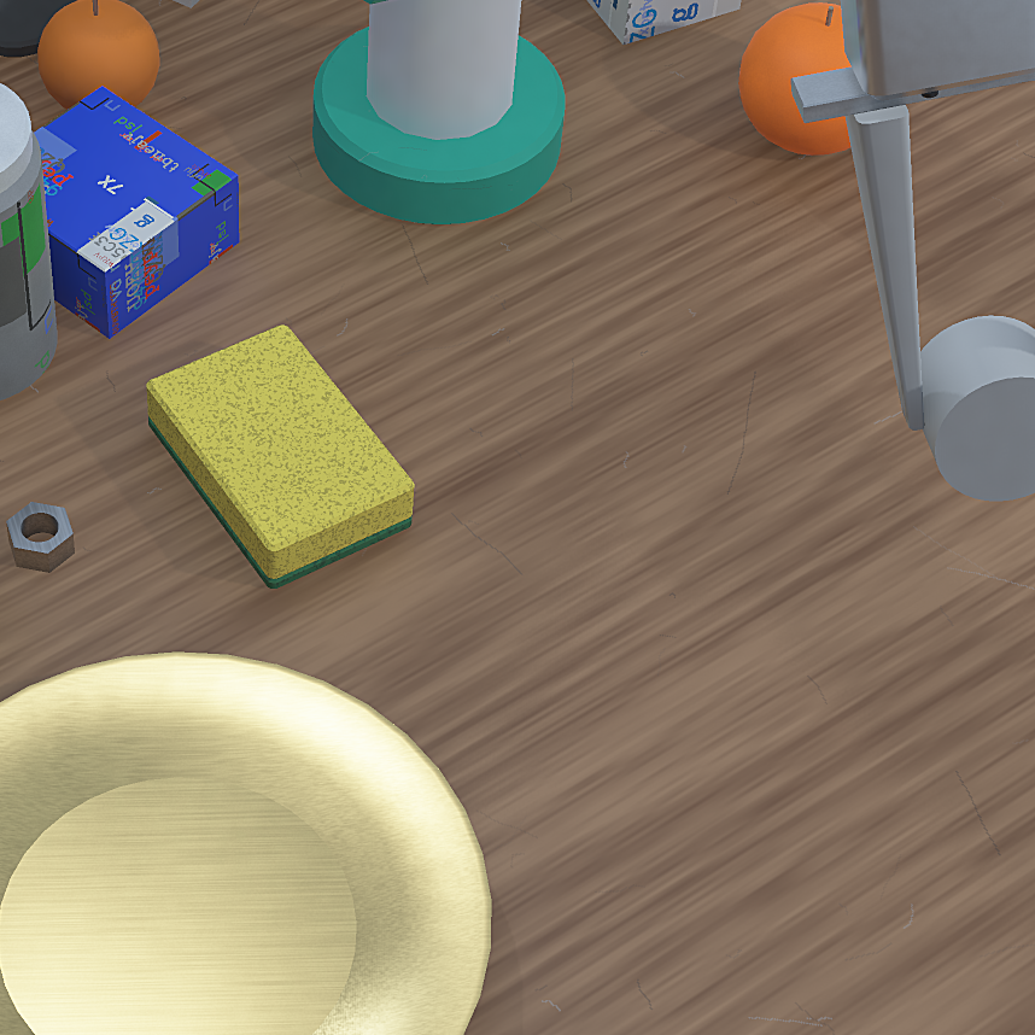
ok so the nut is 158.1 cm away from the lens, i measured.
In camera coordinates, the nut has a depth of 158.1 cm.
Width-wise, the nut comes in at 3.7 cm.
